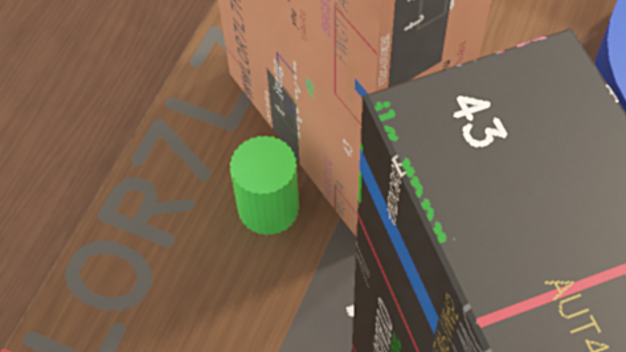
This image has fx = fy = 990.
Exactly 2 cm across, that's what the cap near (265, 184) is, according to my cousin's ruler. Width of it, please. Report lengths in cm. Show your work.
Real size = 2.0 cm (your figure)
Answer: 2.0 cm
